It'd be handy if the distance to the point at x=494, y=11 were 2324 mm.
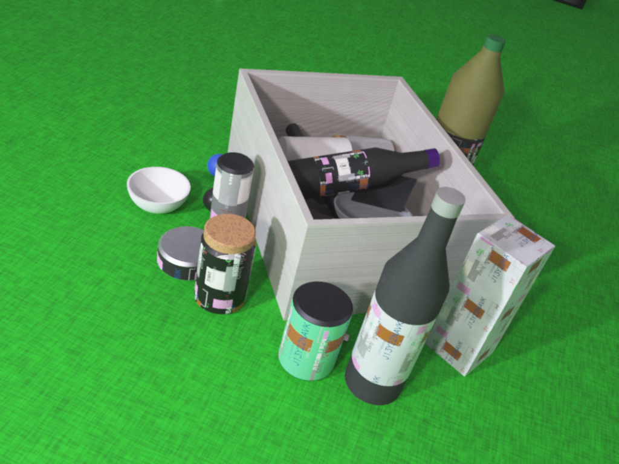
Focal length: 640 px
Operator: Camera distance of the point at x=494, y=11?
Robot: about 2107 mm
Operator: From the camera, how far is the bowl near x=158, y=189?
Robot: about 1026 mm
